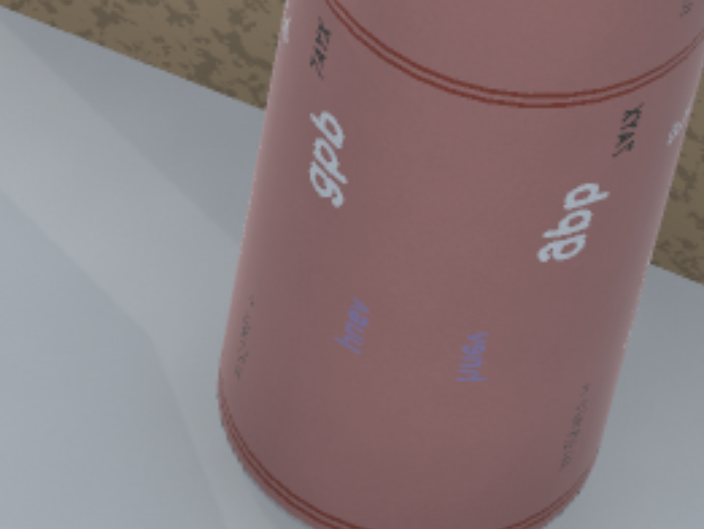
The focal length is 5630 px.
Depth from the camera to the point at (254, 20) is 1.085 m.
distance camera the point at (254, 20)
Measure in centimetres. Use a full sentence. Along the camera's viewing axis, the point at (254, 20) is 108.5 cm out.
